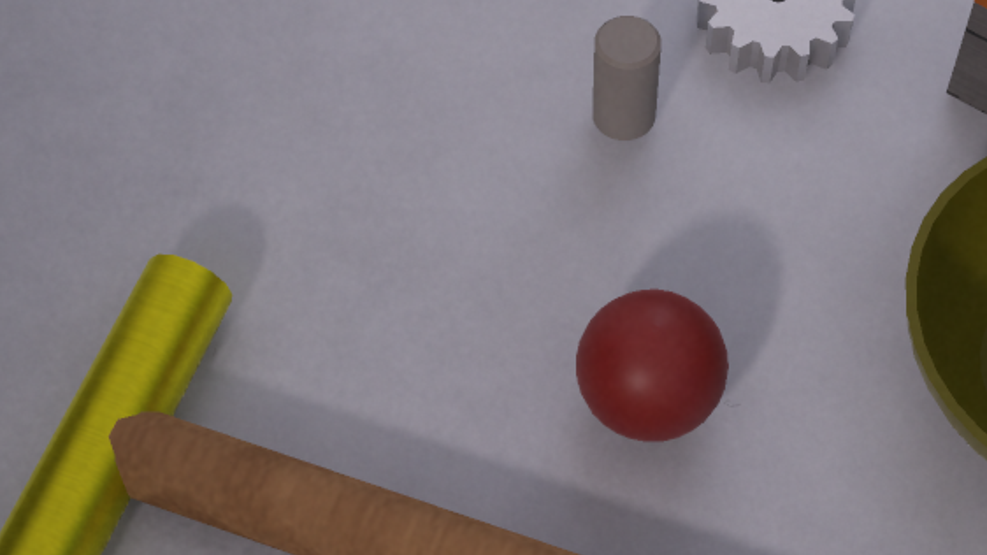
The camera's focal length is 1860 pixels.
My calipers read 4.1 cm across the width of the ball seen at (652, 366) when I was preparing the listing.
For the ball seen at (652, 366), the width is 4.1 cm.
